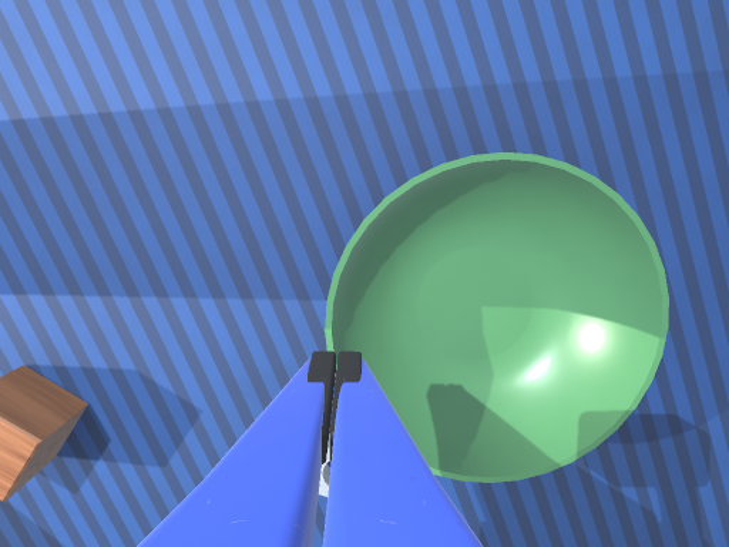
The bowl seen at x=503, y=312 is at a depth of 25 centimeters.
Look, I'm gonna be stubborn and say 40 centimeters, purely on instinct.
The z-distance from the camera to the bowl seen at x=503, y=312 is 25 centimeters.
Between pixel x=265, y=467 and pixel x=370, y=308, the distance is 16 centimeters.
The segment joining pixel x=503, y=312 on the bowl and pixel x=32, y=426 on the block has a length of 25 centimeters.
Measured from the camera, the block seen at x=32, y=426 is 23 centimeters away.
